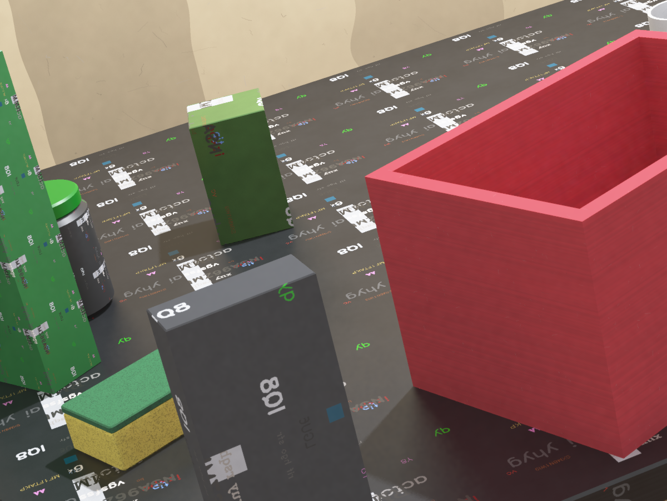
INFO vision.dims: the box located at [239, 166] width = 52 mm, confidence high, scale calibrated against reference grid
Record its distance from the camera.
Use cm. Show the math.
Physical size = 5.2 cm (your figure)
Opposite edges: (202, 176), (276, 157)
Size in the image = √((276 − 202)² + (176 − 157)²) = 76 px
Focal length ≈ 1590 px
Distance = focal length × physical size ÷ size in the image = 1590 × 5.2 ÷ 76 = 108.8 cm
